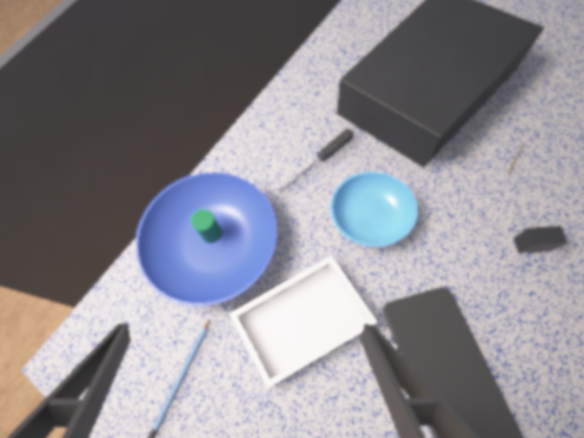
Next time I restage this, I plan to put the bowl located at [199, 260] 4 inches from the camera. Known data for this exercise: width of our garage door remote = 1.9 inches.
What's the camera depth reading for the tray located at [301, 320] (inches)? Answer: The scene depth at the tray located at [301, 320] is 14.9 inches.
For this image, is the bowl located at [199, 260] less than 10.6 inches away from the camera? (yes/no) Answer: no
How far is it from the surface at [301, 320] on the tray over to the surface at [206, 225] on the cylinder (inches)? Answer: Measured point to point, the surface at [301, 320] on the tray and the surface at [206, 225] on the cylinder are 6.1 inches apart.
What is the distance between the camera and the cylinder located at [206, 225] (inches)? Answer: The depth of the cylinder located at [206, 225] is 15.2 inches.
